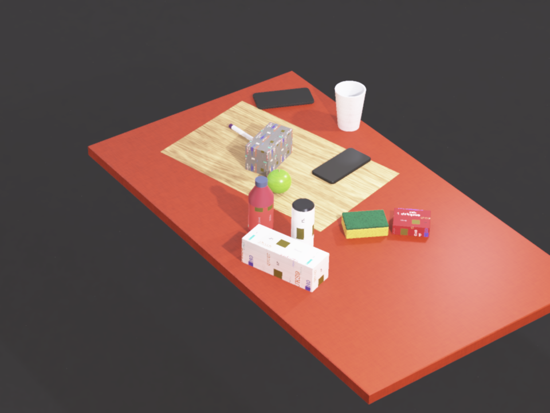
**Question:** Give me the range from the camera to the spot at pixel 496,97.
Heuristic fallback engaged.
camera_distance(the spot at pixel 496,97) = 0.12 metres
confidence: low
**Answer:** 6.2 metres

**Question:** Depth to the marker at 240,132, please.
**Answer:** 4.3 metres

